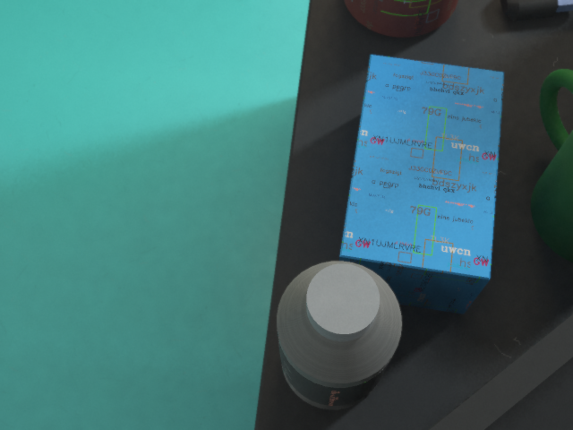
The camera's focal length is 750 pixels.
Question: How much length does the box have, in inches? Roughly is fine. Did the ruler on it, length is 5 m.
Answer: Roughly 5 inches. The 5 m figure must have the wrong number or unit.

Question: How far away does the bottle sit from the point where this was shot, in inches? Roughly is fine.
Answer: Approximately 12 inches

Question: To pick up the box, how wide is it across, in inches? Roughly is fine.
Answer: Approximately 3 inches

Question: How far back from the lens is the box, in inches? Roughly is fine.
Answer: Approximately 15 inches

